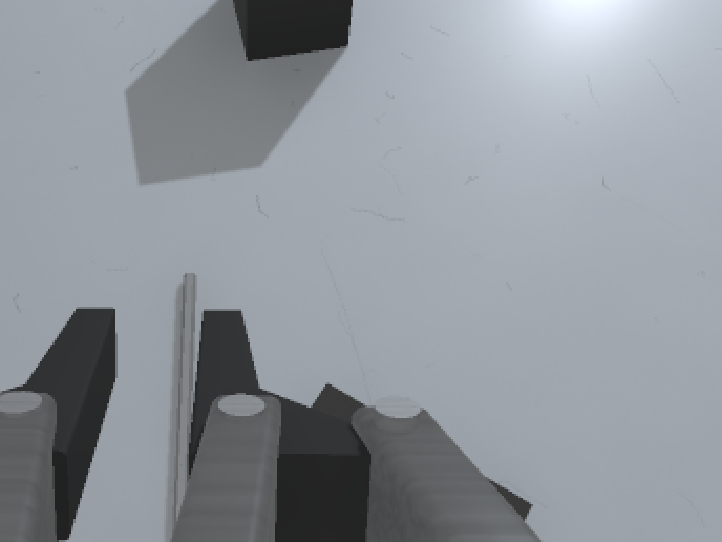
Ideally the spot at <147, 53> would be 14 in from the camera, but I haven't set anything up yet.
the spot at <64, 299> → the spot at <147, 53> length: 3 in
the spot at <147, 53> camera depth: 11 in
